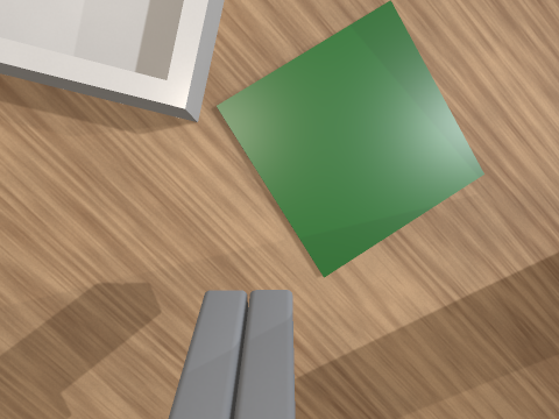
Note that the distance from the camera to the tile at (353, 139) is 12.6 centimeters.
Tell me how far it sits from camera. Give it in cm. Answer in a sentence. The tile at (353, 139) sits 12.6 centimeters from the camera.
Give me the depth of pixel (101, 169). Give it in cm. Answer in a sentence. The camera is separated from pixel (101, 169) by 12.4 centimeters.
